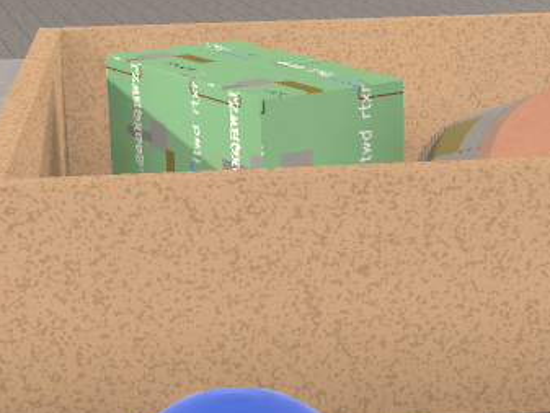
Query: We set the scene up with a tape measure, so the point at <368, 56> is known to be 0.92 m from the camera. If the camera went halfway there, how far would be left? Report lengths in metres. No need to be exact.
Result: 0.46 m.
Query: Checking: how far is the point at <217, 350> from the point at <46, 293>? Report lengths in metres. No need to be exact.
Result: 0.07 m.
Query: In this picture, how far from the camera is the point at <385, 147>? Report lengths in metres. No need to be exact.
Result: 0.74 m.
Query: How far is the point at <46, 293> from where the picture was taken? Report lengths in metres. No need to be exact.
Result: 0.55 m.
